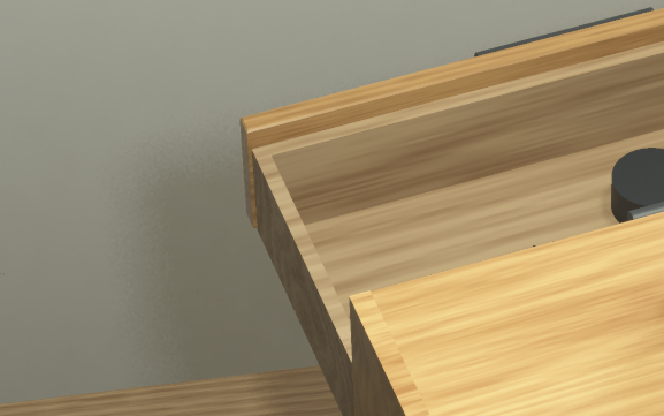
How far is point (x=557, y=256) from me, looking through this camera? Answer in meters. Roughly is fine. approx. 1.8 metres
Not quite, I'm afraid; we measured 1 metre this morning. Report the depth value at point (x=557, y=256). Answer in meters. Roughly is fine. 1 metre
